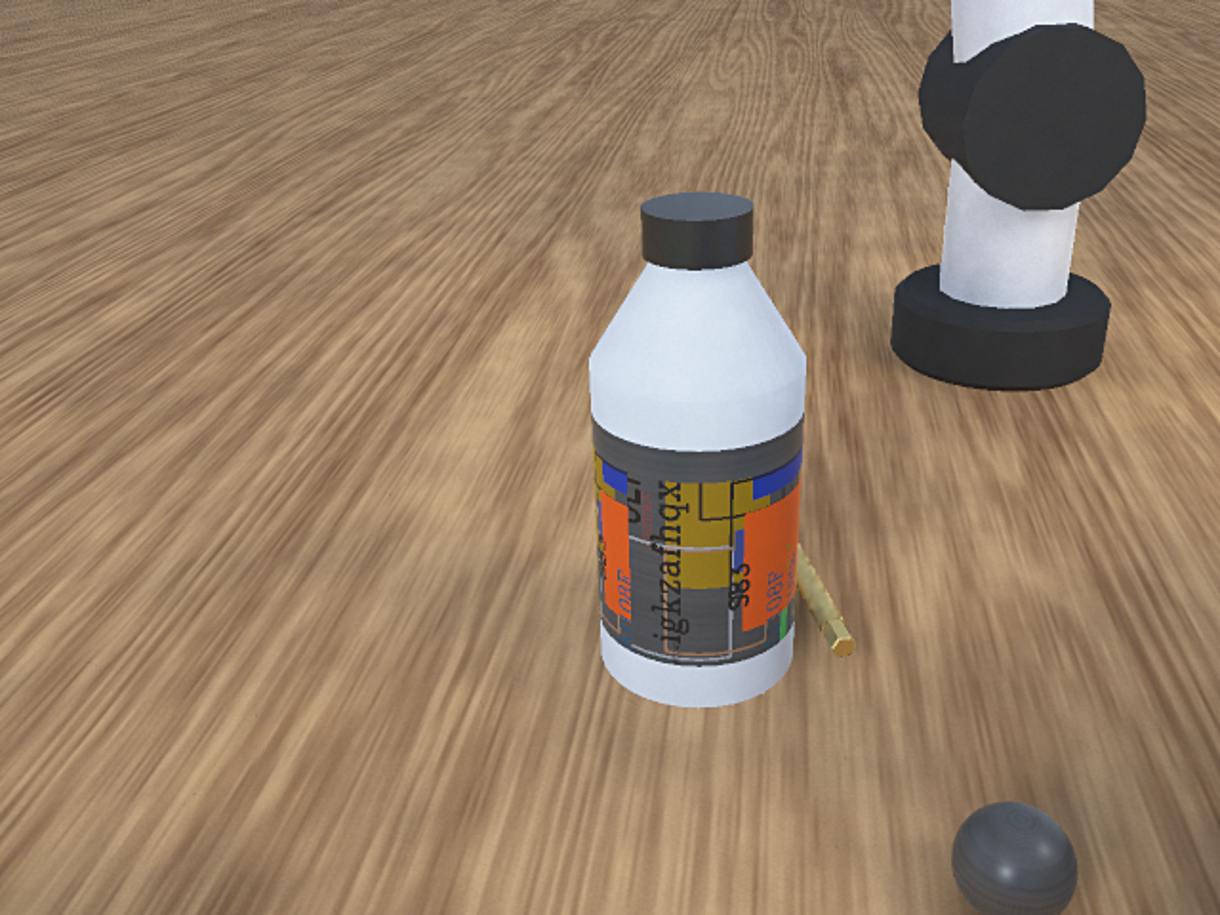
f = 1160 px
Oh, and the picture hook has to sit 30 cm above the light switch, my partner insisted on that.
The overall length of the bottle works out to 14.8 cm.
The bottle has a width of 5.8 cm.
